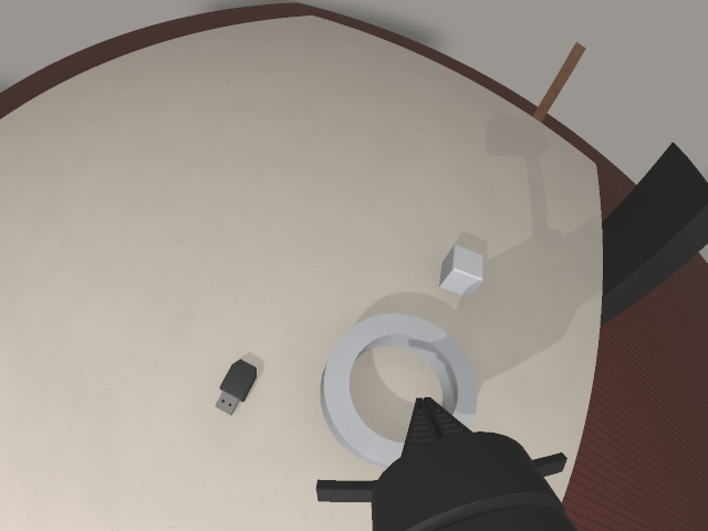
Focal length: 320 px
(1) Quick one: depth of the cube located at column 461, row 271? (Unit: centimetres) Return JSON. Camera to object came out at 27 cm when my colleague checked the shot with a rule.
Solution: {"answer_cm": 27}
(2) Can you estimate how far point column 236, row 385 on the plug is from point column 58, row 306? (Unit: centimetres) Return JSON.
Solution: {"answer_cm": 18.6}
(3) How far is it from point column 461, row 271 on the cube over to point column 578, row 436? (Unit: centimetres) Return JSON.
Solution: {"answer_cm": 20.8}
